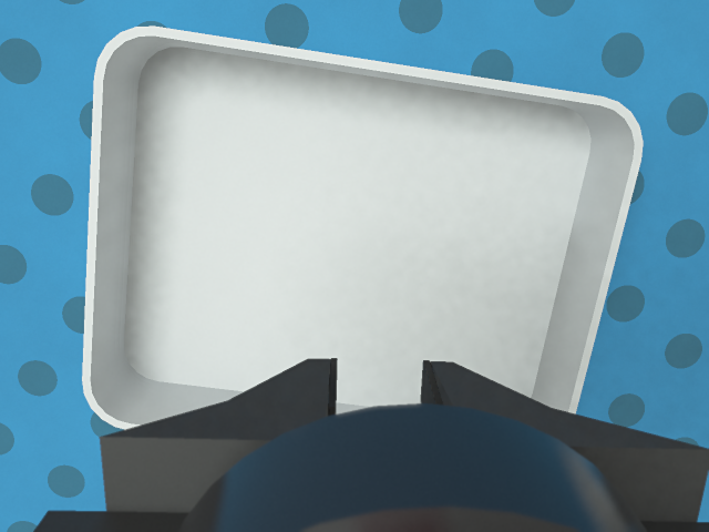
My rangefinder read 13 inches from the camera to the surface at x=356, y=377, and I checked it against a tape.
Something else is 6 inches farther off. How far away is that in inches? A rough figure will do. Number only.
19
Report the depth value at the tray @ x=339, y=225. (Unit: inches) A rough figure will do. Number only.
12
